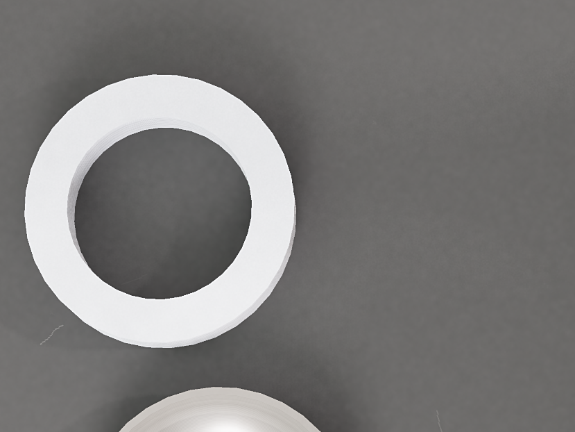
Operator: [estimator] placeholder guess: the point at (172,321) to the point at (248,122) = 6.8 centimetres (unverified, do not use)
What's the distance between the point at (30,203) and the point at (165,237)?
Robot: 6 centimetres.
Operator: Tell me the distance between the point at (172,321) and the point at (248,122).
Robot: 8.7 centimetres.
